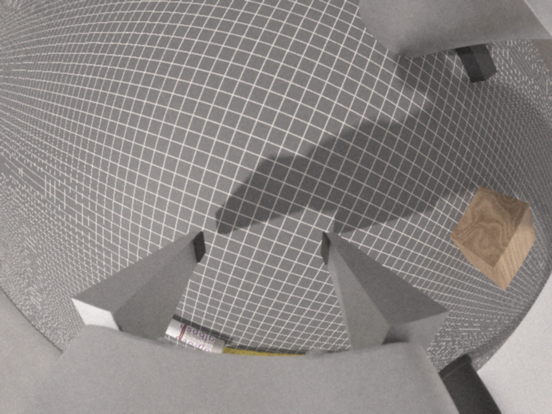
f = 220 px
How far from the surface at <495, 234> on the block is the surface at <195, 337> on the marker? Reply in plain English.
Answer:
I get 260 mm.
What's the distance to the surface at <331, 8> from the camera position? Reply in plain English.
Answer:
Estimated at 95 mm.
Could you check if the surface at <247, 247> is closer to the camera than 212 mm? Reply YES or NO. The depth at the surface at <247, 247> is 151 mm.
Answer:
YES
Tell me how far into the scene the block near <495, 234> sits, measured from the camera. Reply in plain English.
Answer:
104 mm from the camera.
